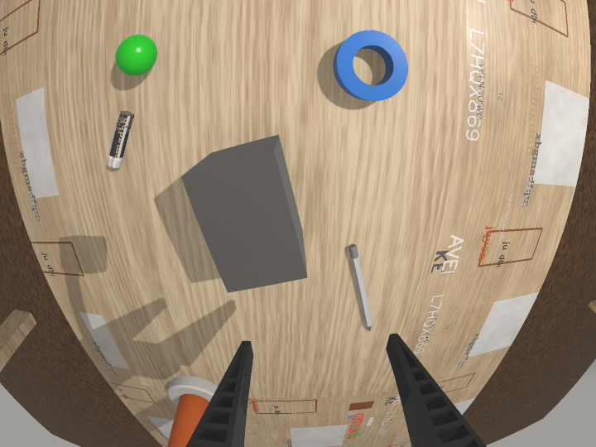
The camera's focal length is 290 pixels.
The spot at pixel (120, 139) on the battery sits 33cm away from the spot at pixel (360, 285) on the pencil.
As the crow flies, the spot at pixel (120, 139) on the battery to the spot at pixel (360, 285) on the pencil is 33cm.
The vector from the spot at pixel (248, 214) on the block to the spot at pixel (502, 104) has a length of 31.9cm.
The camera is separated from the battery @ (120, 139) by 25.6cm.
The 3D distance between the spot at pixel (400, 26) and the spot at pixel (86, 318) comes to 61.9cm.
